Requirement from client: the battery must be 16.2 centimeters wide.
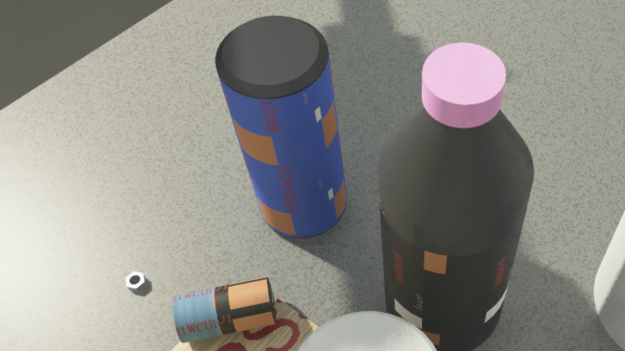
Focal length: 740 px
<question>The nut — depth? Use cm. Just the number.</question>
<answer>42.5</answer>
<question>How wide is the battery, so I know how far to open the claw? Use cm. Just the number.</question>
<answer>2.5</answer>
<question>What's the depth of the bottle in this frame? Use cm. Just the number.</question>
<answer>28.9</answer>
